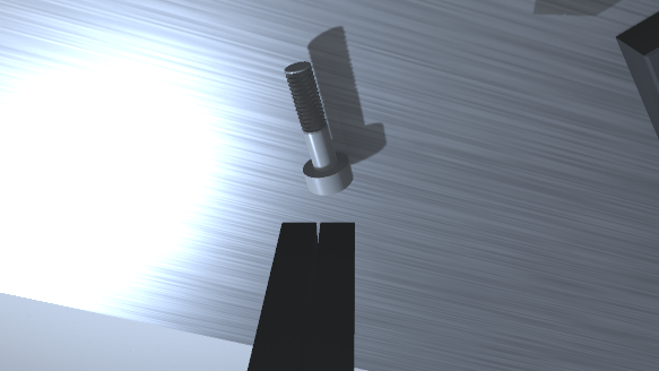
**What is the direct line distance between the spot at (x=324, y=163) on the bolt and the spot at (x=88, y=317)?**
153 cm

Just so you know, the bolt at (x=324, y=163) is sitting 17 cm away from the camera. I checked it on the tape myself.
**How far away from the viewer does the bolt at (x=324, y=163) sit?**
17 cm

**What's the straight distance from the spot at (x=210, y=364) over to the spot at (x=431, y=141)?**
157.9 cm

